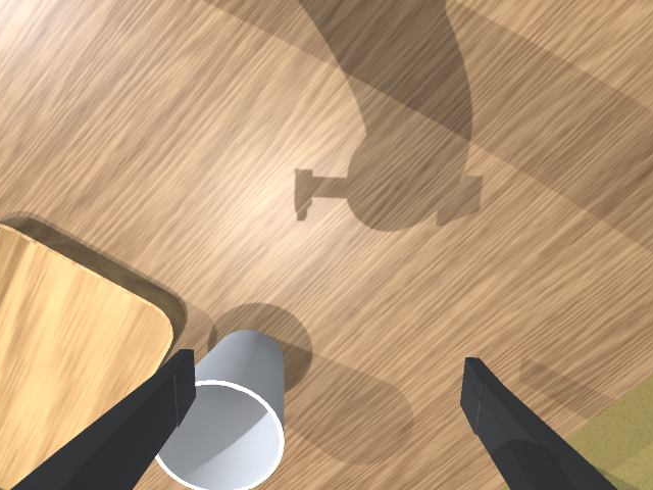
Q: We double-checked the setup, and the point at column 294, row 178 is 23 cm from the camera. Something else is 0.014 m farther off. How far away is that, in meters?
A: 0.244
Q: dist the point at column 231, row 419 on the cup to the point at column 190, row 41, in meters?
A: 0.215
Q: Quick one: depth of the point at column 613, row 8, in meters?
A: 0.202
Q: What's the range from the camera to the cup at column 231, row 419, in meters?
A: 0.243
